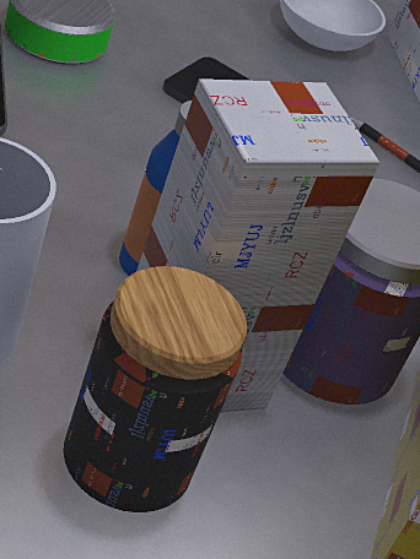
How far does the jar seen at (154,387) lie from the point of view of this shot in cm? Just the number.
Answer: 58
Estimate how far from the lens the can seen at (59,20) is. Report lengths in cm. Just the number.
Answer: 92.9
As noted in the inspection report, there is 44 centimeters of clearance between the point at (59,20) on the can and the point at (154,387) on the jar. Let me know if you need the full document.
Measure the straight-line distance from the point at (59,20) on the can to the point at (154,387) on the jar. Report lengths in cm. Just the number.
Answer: 44
